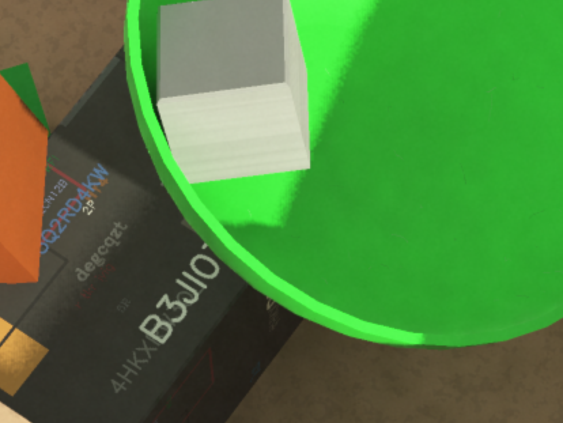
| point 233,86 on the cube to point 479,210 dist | 10.9 cm |
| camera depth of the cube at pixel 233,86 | 86.5 cm |
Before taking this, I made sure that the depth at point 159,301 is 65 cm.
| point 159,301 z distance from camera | 65 cm |
